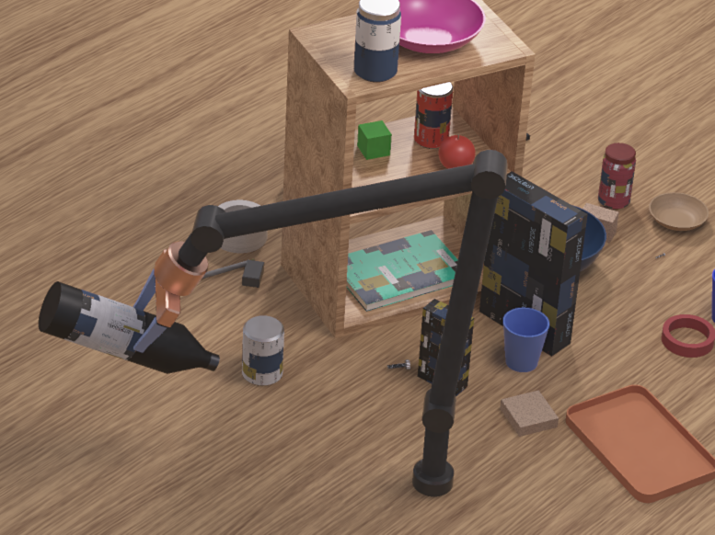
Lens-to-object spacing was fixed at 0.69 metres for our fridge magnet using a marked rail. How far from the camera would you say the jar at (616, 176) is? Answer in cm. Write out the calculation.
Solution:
True size ~ 13.6 cm
Edge pixels: (612, 209), (622, 142)
Apparent size = sqrt((622 - 612)**2 + (209 - 142)**2) = 68 px
Focal length ~ 2350 px
Depth = focal length * true size / apparent size = 2350 * 13.6 / 68 = 470.0 cm
